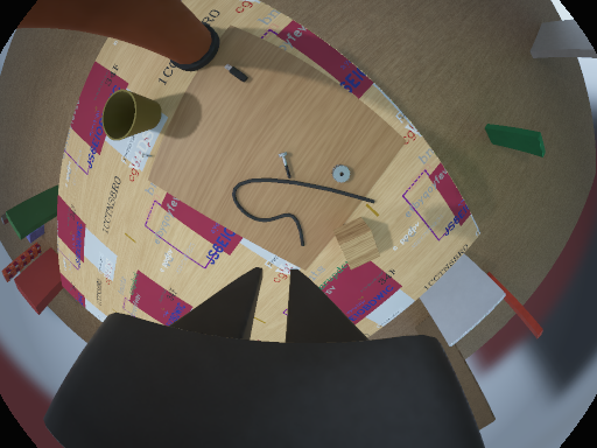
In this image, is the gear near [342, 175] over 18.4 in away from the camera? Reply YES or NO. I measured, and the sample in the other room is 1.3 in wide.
NO
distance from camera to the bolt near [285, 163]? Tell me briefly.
The depth of the bolt near [285, 163] is 13.3 in.
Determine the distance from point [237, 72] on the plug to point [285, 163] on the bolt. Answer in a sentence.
The segment joining point [237, 72] on the plug and point [285, 163] on the bolt has a length of 6.8 in.
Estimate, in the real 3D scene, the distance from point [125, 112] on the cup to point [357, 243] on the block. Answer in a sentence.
Going straight from point [125, 112] on the cup to point [357, 243] on the block covers 18.5 in.
